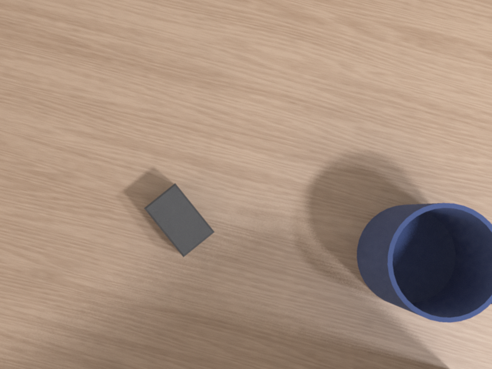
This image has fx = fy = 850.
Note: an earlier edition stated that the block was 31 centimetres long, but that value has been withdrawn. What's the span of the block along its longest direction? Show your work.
Depth ≈ 57.0 cm
Edge pixels: (159, 195), (198, 244)
Size in the image = √((198 - 159)² + (244 - 195)²) = 63 px
True size = depth × size in the image / focal length = 57.0 × 63 / 850 = 4.2 cm
